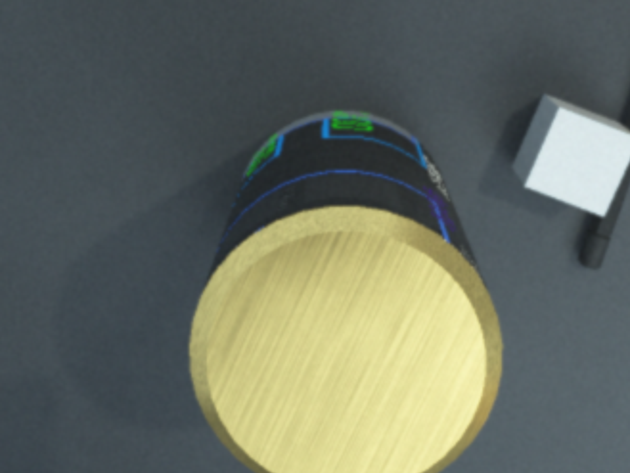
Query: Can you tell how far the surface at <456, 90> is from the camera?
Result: ~13.5 in.
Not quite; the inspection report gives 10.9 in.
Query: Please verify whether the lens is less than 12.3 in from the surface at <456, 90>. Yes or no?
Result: Yes.
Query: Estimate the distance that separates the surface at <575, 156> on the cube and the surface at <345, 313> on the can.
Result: ~3.8 in.
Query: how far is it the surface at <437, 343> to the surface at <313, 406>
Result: ~0.9 in.
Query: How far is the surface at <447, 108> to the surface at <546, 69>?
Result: ~1 in.
